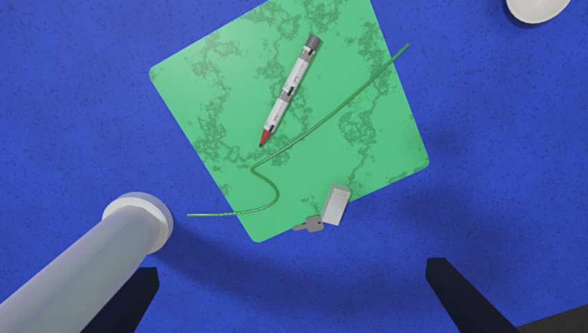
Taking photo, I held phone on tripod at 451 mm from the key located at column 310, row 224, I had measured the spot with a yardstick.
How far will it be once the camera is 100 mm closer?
351 mm
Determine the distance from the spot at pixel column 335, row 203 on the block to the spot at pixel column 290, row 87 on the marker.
around 172 mm
